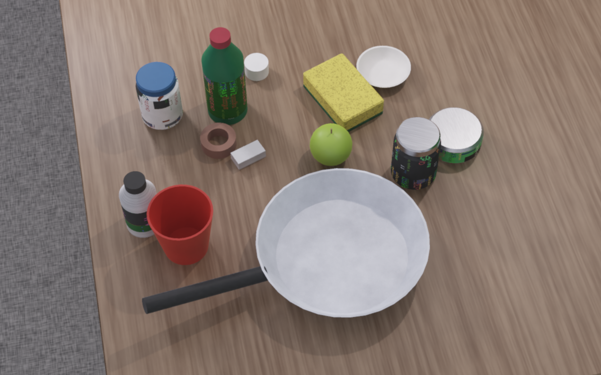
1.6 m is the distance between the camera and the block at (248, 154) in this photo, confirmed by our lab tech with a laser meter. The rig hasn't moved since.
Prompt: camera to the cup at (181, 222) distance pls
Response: Around 1.54 m

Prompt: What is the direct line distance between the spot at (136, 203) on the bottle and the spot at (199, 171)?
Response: Around 0.15 m

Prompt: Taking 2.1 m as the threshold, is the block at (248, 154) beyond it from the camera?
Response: No

